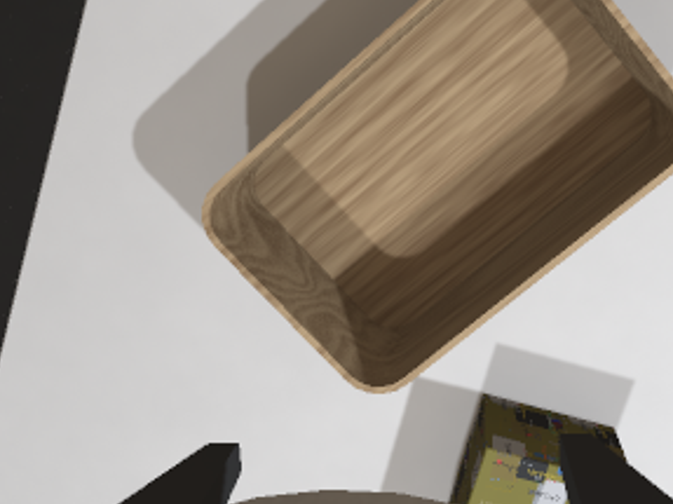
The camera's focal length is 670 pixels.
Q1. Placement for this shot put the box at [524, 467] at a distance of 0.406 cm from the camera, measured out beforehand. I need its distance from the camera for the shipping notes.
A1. That 0.406 cm doesn't fit this picture. I'd estimate 0.406 m.

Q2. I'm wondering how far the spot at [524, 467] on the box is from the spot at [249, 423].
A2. 0.196 m

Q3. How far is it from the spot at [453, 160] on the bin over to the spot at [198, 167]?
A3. 0.164 m

